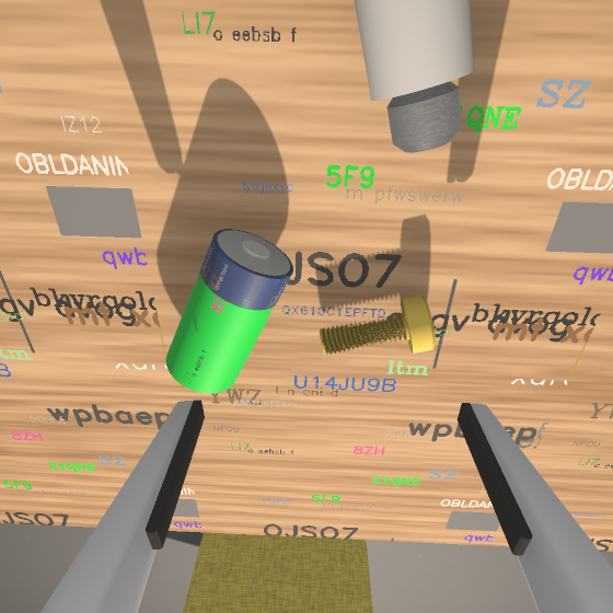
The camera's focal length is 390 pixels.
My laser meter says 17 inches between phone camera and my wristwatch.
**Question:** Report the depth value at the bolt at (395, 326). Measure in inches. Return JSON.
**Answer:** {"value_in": 5}

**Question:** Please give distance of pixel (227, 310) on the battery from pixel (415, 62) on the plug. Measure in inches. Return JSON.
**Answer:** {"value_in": 3}

